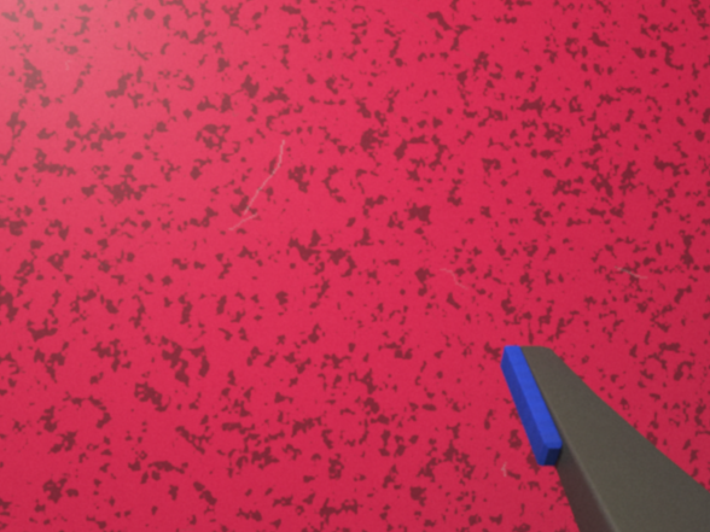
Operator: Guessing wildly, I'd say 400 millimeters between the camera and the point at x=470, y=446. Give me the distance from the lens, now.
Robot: The depth is 185 millimeters.
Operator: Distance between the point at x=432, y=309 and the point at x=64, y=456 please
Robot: Around 121 millimeters, point to point.
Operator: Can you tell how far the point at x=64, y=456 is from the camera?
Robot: It's 160 millimeters away.
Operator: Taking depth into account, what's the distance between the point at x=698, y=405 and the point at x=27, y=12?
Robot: Around 256 millimeters, point to point.
